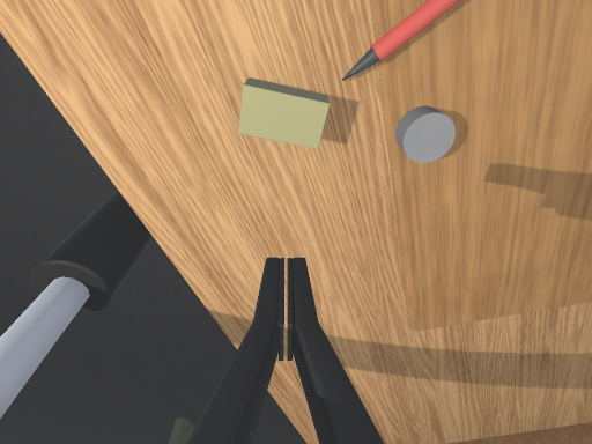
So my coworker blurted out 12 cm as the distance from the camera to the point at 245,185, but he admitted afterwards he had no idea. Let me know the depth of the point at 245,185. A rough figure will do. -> 32 cm.
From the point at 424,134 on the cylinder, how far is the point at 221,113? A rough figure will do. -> 18 cm.
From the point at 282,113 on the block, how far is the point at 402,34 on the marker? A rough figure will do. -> 11 cm.
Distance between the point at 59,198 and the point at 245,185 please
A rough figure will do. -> 136 cm.
